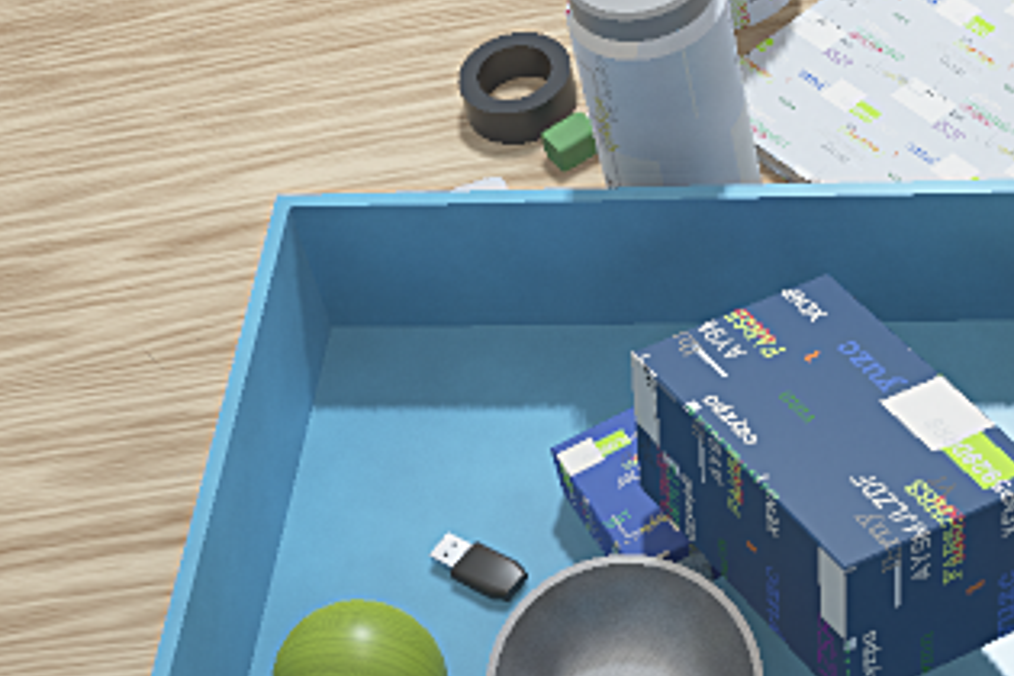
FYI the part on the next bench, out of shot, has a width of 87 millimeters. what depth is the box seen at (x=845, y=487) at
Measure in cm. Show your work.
Actual size ≈ 9.9 cm
Edges: (734, 583), (949, 384)
Size in the image = √((949 − 734)² + (583 − 384)²) = 293 px
Focal length ≈ 3140 px
Depth = focal length × actual size / size in the image = 3140 × 9.9 / 293 = 106.1 cm
